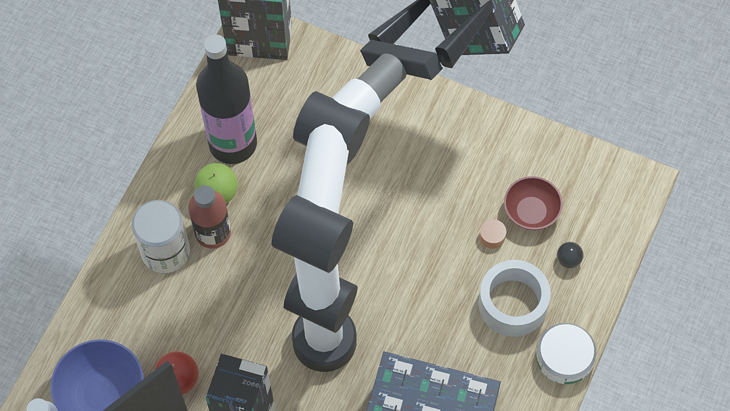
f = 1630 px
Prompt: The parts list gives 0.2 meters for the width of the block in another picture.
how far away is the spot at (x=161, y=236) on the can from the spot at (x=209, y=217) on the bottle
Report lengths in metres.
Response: 0.08 meters

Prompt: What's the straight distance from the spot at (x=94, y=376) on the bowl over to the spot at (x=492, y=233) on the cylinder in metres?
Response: 0.63 meters

